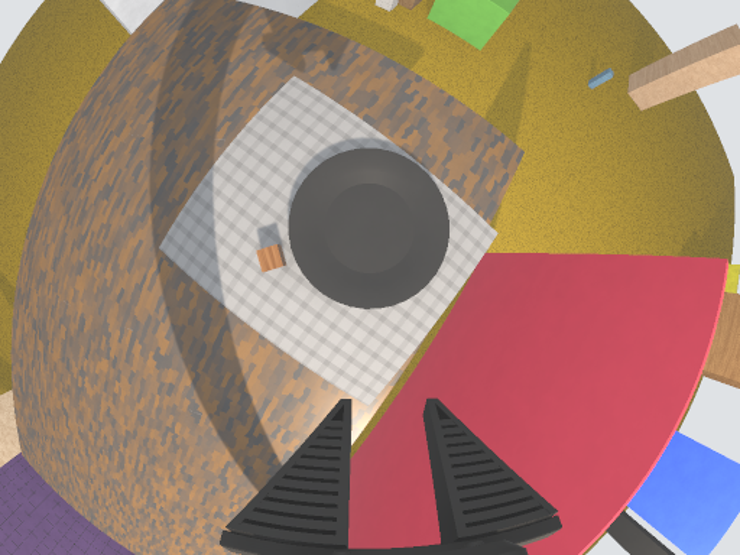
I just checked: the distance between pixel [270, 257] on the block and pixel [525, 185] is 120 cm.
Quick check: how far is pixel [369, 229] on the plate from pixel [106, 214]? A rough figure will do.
About 44 cm
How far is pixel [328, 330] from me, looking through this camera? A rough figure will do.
About 39 cm
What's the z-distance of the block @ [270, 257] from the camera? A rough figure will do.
About 35 cm
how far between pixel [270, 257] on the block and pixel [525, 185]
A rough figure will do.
120 cm
